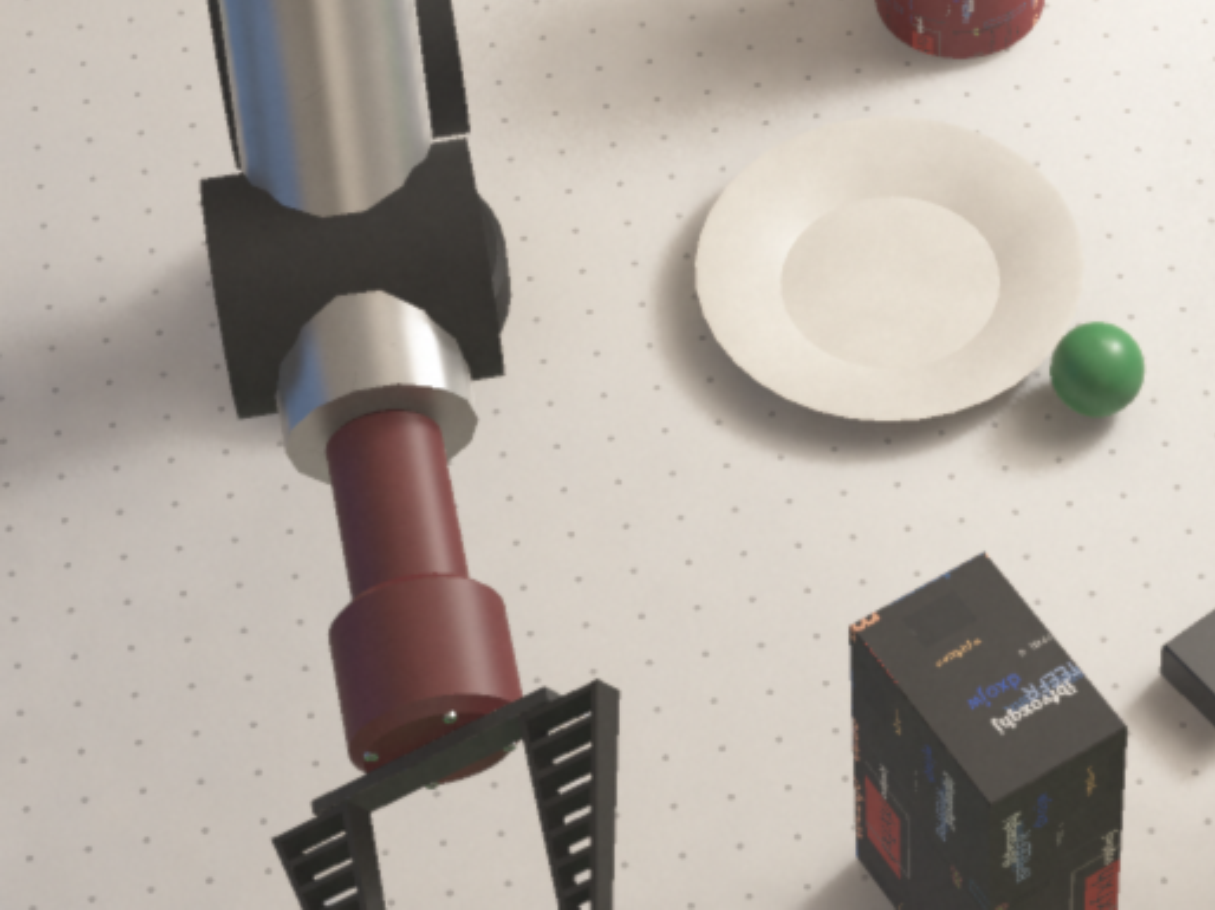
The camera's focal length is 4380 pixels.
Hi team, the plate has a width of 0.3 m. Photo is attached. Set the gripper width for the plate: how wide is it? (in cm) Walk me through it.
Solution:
Real size ≈ 30.0 cm (from the question)
There's nothing to calculate: the width is 30.0 cm.
